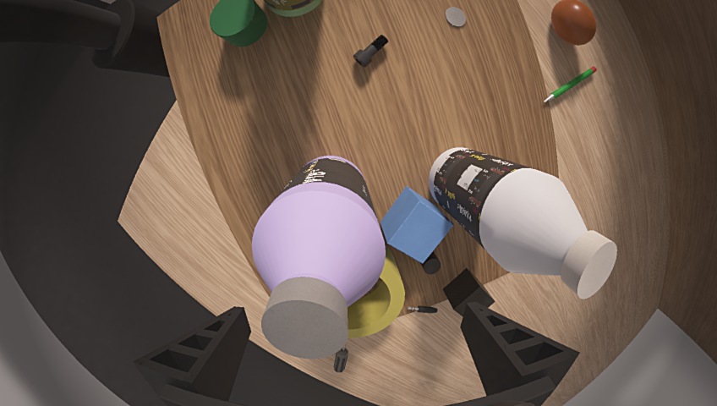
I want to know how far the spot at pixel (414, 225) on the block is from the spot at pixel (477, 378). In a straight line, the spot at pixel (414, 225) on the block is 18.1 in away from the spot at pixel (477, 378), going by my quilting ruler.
18.1 in
